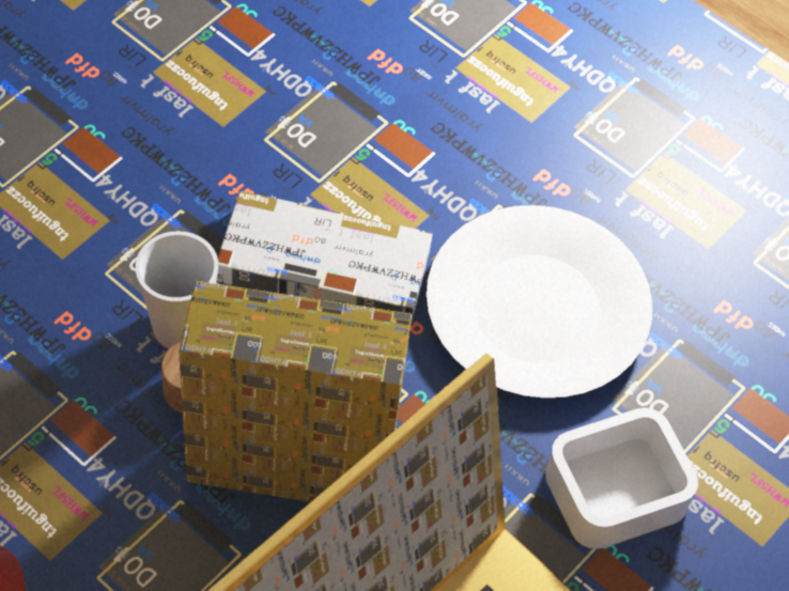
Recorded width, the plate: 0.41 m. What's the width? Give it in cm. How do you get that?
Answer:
True size = 41.0 cm (as stated)
So the width is 41.0 cm.
